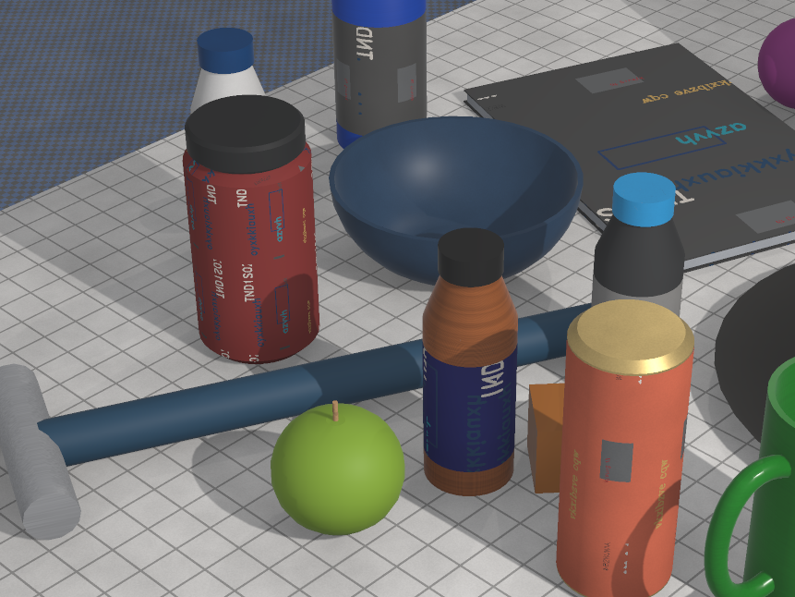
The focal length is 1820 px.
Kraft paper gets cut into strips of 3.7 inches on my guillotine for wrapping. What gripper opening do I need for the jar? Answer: 2.5 inches
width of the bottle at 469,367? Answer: 1.7 inches
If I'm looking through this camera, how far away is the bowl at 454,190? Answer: 42.7 inches
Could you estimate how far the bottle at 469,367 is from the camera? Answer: 32.7 inches
